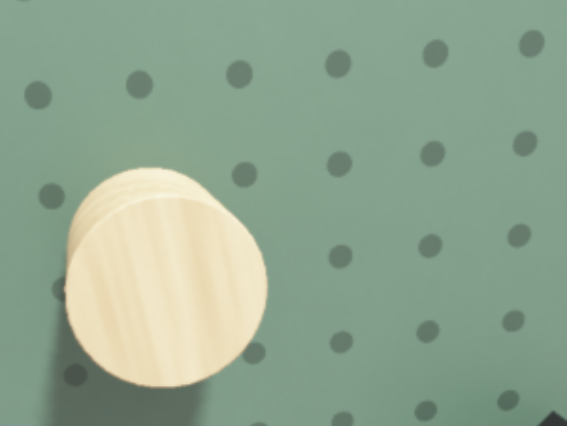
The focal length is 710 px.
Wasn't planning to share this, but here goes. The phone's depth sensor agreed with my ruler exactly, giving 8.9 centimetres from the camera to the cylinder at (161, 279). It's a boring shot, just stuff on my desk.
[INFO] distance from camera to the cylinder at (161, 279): 8.9 centimetres.
